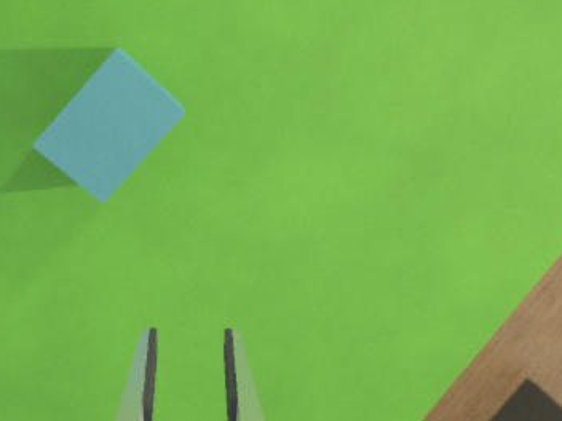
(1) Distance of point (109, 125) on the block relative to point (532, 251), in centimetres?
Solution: approx. 24 cm
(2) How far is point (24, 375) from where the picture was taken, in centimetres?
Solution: approx. 28 cm
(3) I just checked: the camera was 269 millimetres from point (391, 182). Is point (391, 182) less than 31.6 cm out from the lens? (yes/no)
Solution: yes
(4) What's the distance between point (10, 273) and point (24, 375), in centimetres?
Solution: approx. 5.5 cm
